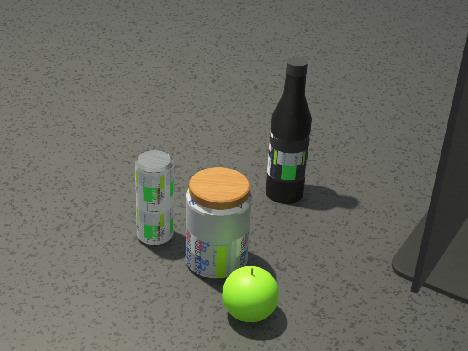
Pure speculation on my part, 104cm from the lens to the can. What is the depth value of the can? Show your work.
Physical size ≈ 5.2 cm
Endpoints: (135, 197), (173, 197)
Size in pixels = 173 - 135 = 38 px
Focal length ≈ 840 px
Depth = focal length · physical size / size in pixels = 840 · 5.2 / 38 = 114.9 cm
